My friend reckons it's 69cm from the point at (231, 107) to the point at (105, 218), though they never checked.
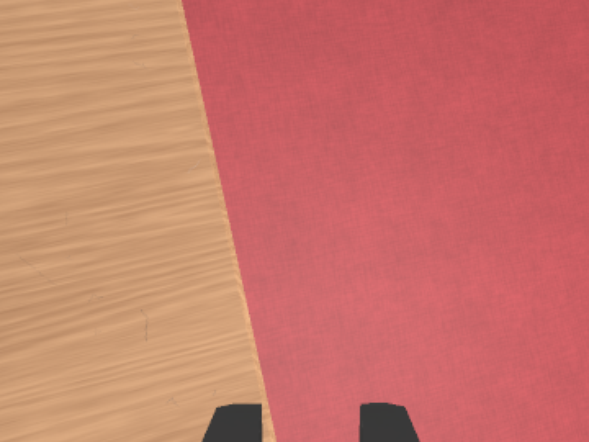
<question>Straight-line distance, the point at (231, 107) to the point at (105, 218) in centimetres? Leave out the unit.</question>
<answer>76.5</answer>
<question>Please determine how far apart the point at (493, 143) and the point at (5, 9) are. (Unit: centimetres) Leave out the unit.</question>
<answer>89</answer>
